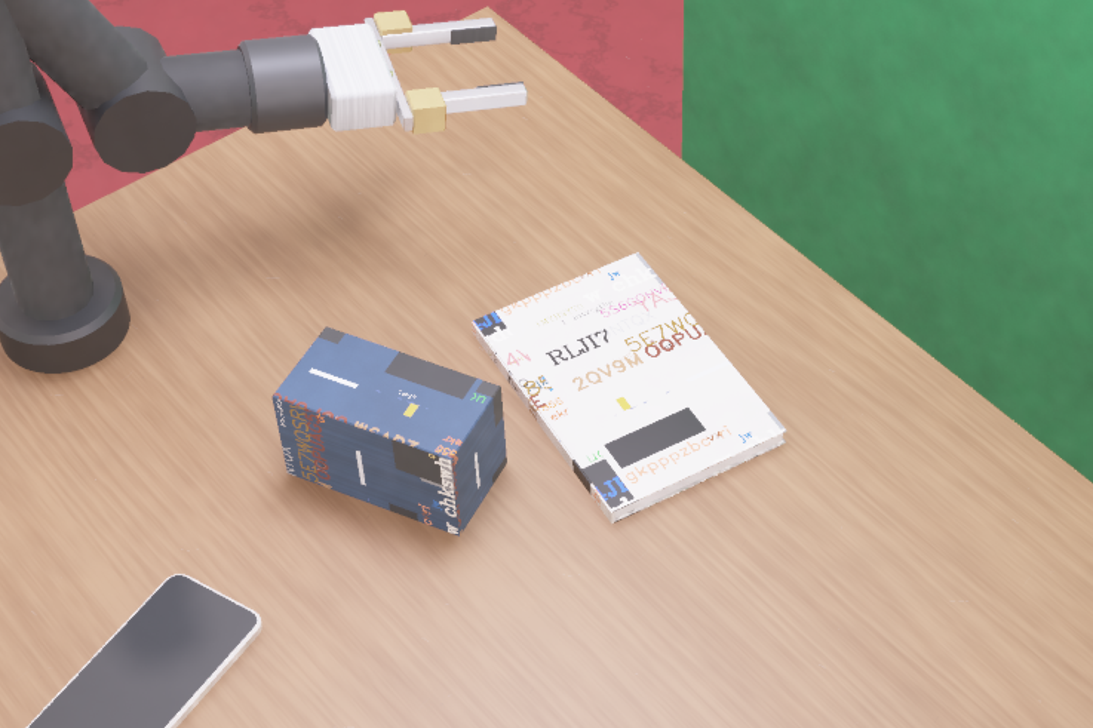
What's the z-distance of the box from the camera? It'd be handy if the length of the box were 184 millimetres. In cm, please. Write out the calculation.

Real span ≈ 14.1 cm
Endpoints: (279, 388), (501, 469)
Span in the image = √((501 − 279)² + (469 − 388)²) = 236 px
Focal length ≈ 2050 px
Distance from the camera = focal length × real span / span in the image = 2050 × 14.1 / 236 = 122.5 cm
